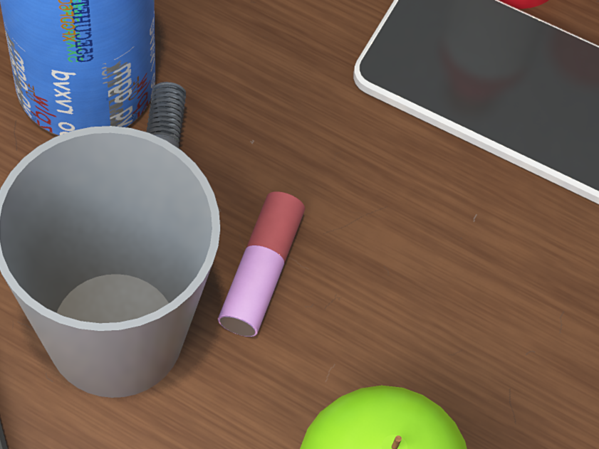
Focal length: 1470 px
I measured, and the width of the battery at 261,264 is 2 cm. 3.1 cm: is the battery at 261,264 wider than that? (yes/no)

no

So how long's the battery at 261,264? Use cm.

7.6 cm

